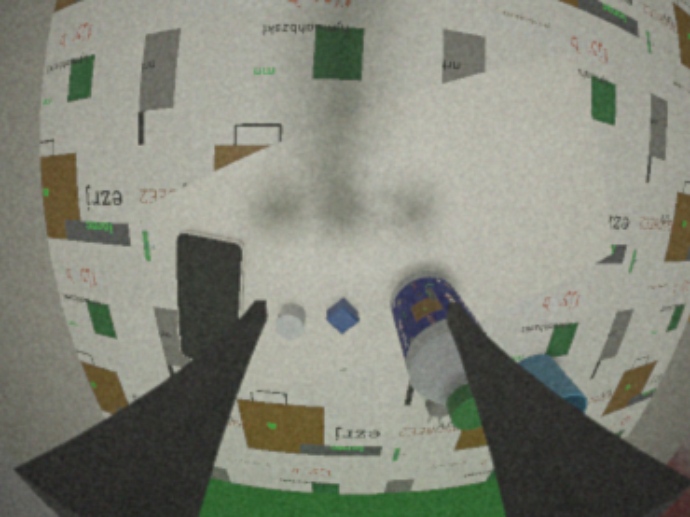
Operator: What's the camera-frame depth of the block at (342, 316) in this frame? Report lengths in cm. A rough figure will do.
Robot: Approximately 29 cm.
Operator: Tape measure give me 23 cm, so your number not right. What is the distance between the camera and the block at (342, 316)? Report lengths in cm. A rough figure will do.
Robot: 23 cm.
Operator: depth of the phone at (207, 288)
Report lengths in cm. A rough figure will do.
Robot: Approximately 24 cm.
